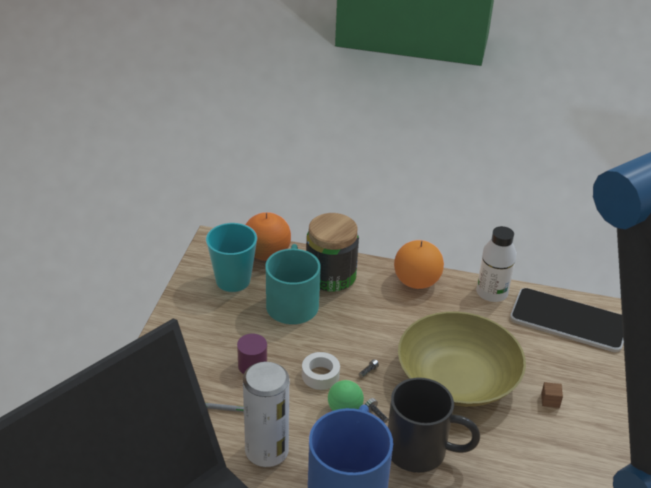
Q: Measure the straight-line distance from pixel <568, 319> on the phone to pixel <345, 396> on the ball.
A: 36.9 cm
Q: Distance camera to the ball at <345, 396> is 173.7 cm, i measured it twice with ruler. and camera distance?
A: 173.7 cm
